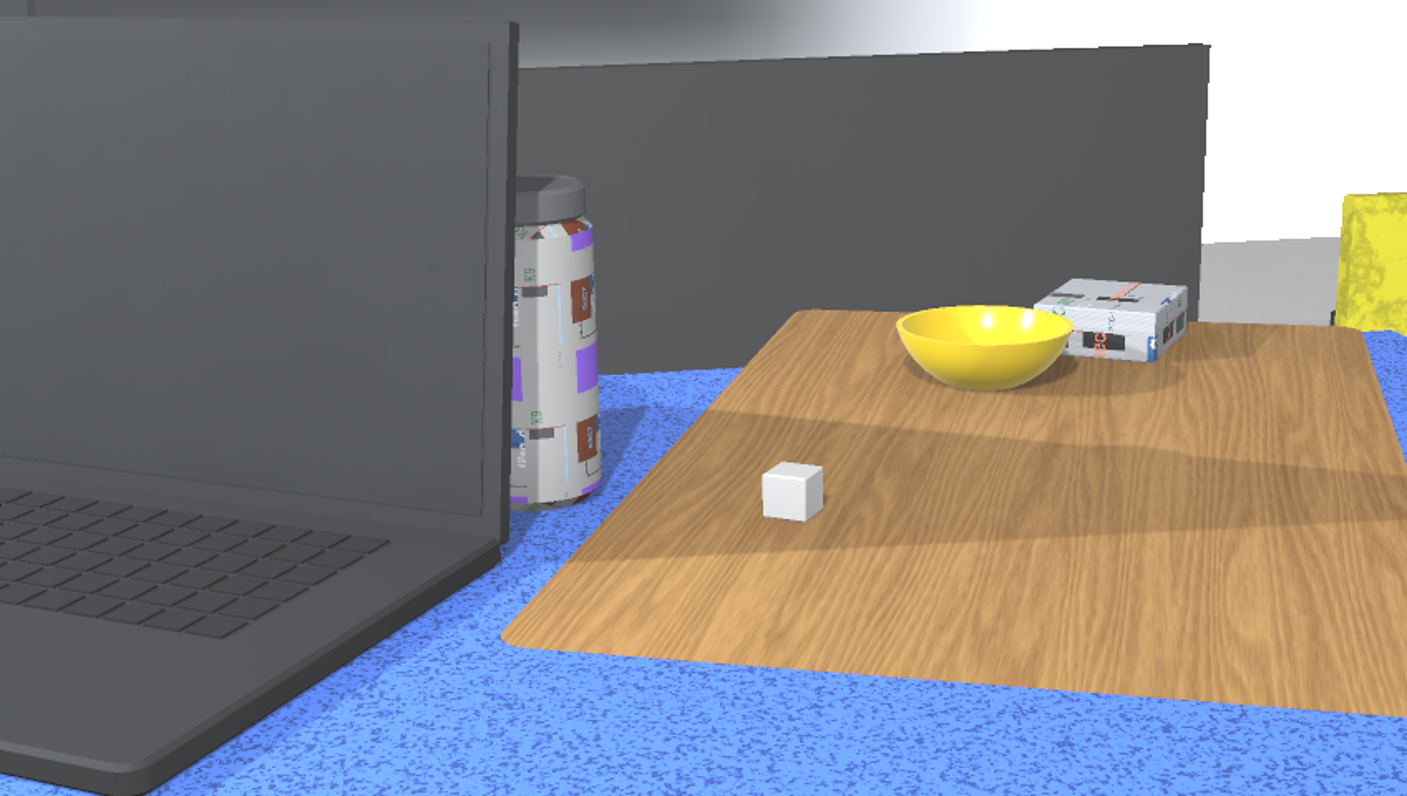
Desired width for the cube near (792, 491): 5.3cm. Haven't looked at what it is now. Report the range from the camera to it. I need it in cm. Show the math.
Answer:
Actual size ≈ 2.6 cm
Edges: (764, 491), (822, 491)
Apparent size = 822 - 764 = 58 px
Focal length ≈ 1910 px
Depth = focal length · actual size / apparent size = 1910 · 2.6 / 58 = 85.6 cm
